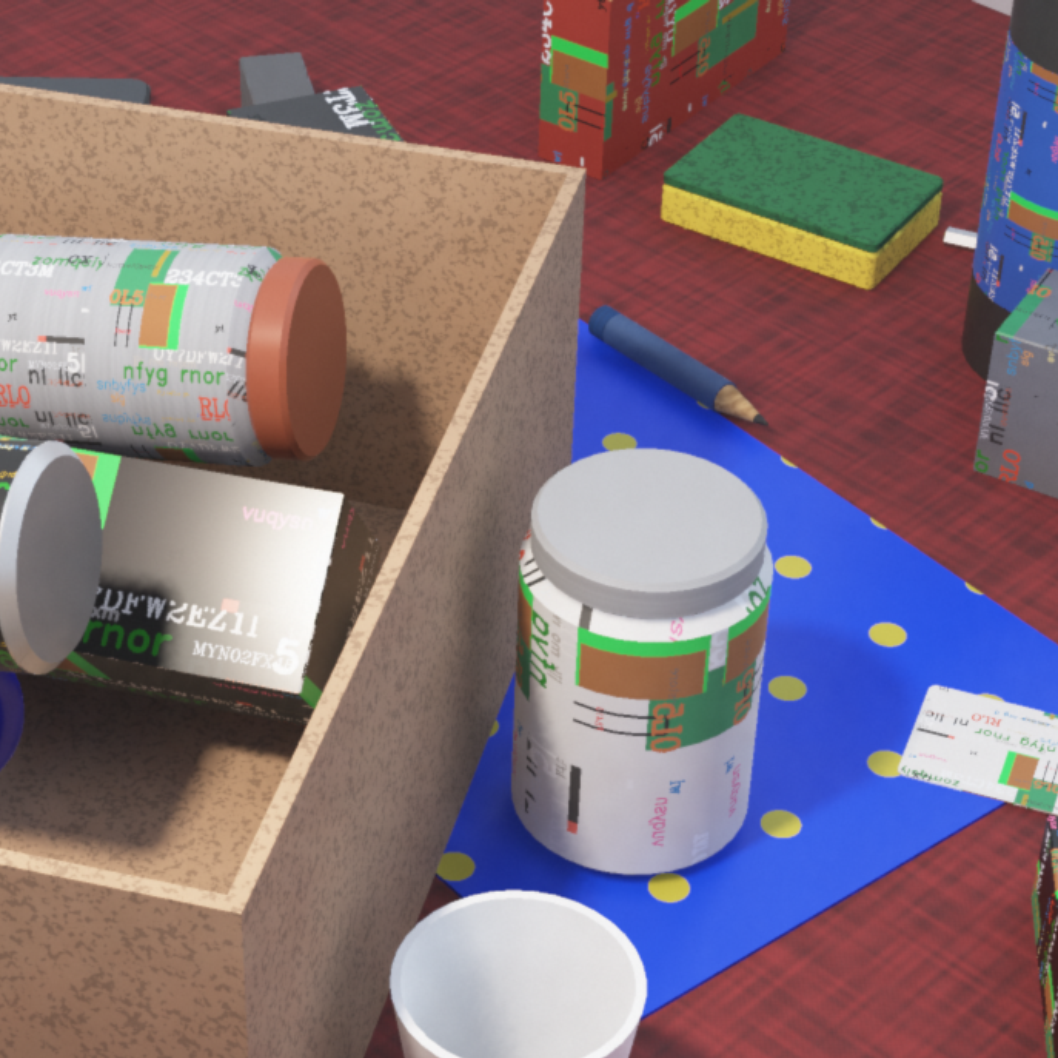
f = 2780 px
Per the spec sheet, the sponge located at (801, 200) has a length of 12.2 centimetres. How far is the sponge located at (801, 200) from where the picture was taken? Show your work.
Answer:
Real size ≈ 12.2 cm (from the question)
Edges: (677, 161), (921, 239)
Size in pixels = √((921 - 677)² + (239 - 161)²) = 256 px
Depth = focal length × real size / size in pixels = 2780 × 12.2 / 256 = 132.5 cm
